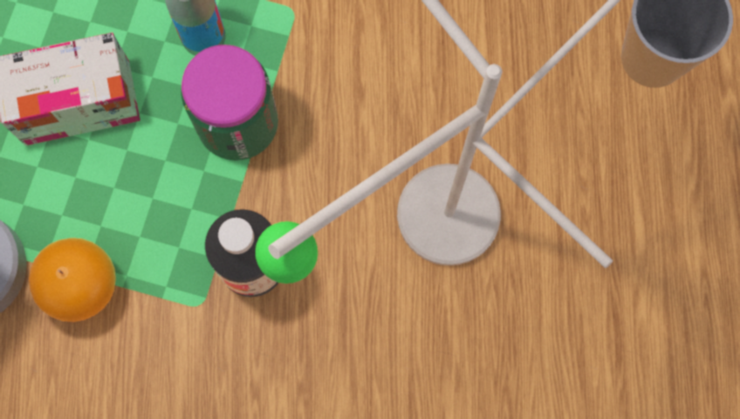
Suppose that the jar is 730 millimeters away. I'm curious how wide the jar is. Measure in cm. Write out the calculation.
Depth = 73.0 cm (your figure)
Edge pixels: (191, 121), (268, 83)
Apparent size = √((268 − 191)² + (121 − 83)²) = 86 px
Focal length ≈ 1070 px
Real size = depth × apparent size / focal length = 73.0 × 86 / 1070 = 5.9 cm
